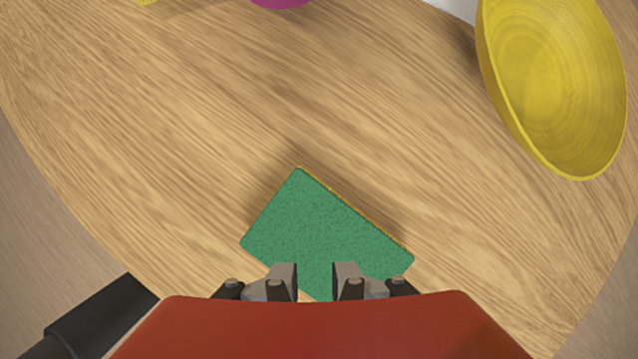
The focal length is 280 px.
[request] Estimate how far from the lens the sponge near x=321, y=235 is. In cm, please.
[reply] 18.6 cm
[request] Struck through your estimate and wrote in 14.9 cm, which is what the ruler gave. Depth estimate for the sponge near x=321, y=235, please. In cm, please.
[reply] 14.9 cm
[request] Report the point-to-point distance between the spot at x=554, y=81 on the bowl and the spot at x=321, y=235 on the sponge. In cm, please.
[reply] 21.3 cm
